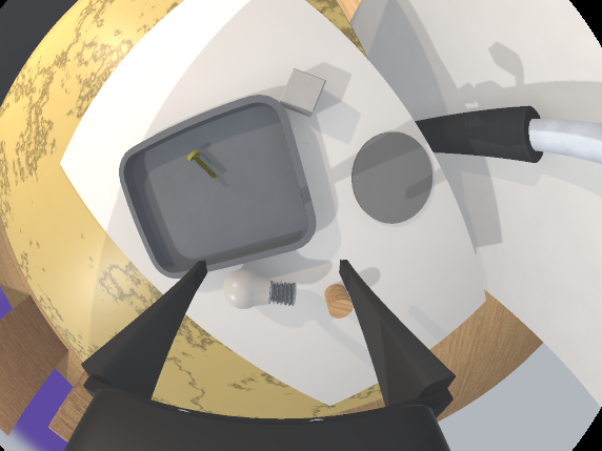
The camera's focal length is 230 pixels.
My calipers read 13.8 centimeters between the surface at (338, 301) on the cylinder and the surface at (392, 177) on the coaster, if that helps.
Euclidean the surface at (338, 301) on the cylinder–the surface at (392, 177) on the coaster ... 13.8 centimeters.
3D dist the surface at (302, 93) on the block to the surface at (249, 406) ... 50.3 centimeters.
